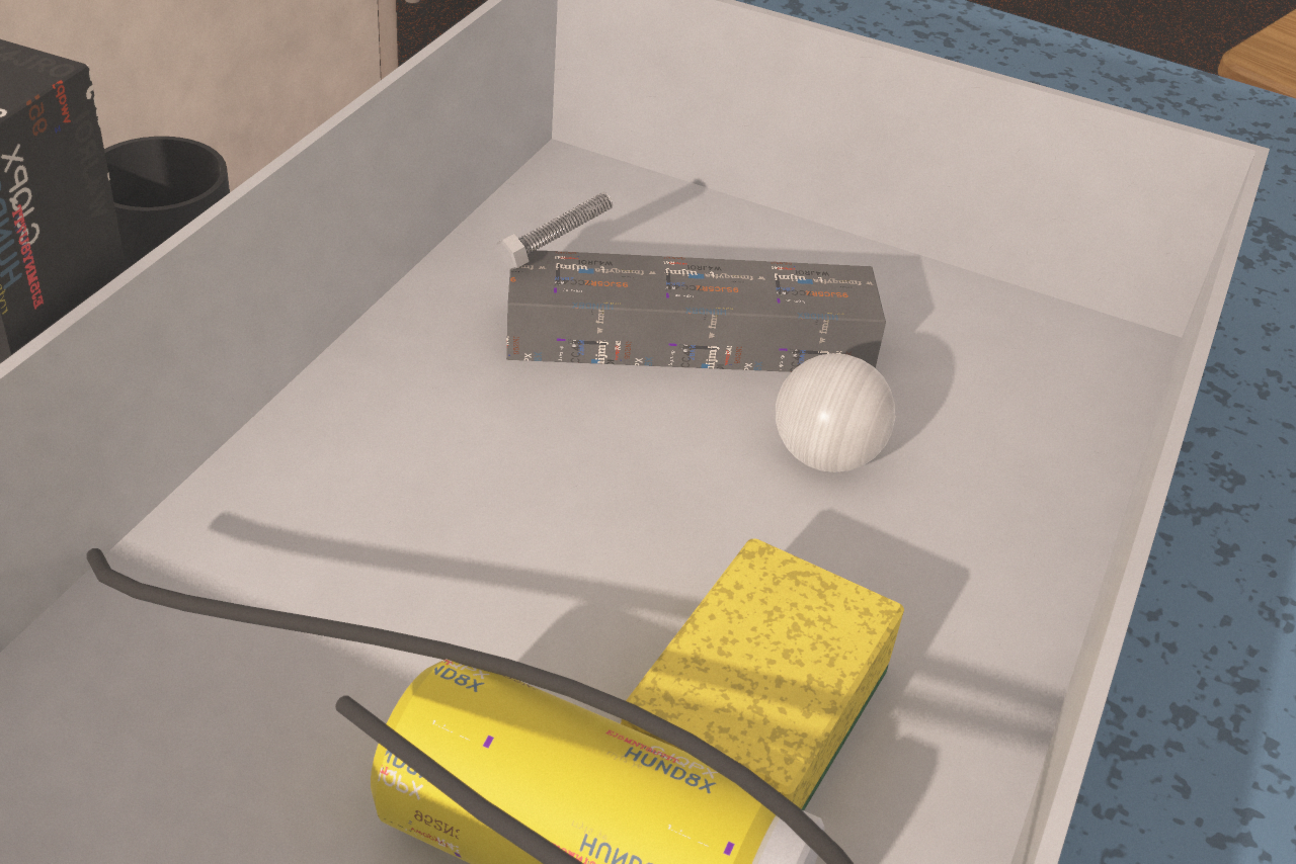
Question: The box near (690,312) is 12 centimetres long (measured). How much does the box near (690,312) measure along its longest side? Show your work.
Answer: Real size ≈ 12.0 cm (your figure)
No estimate is needed, so the answer is 12.0 cm.
